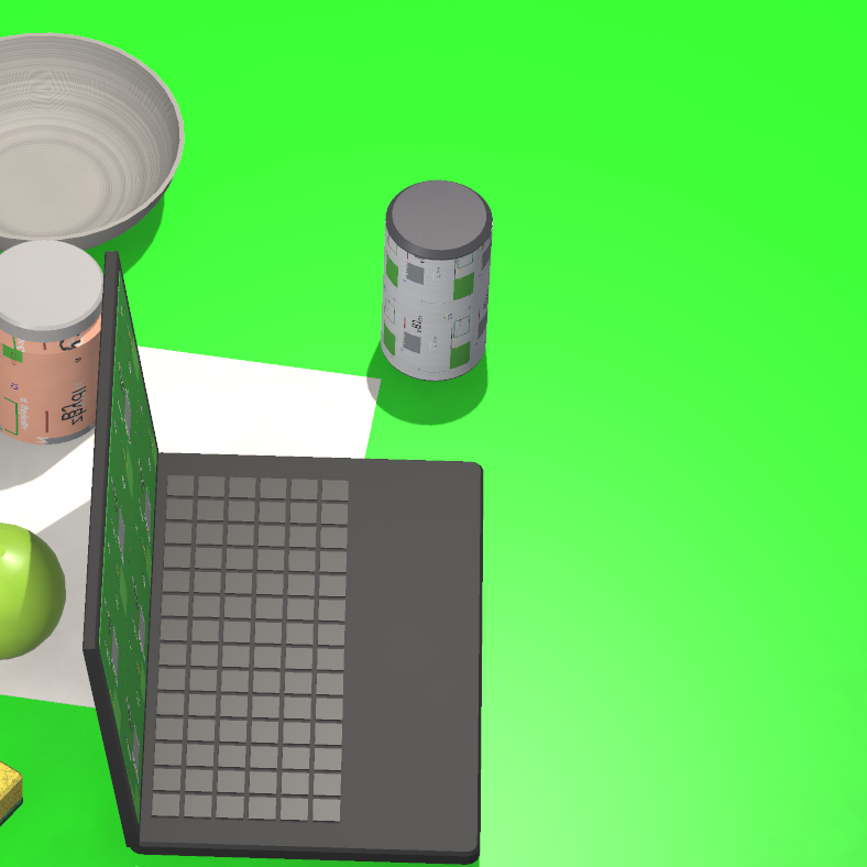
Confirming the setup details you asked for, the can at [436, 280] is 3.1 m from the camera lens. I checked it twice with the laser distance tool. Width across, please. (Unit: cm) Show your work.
Distance ≈ 310.0 cm (as stated)
Edge pixels: (383, 278), (489, 283)
Span in the image = √((489 − 383)² + (283 − 278)²) = 106 px
Focal length ≈ 6910 px
True span = distance × span in the image ÷ focal length = 310.0 × 106 ÷ 6910 = 4.8 cm
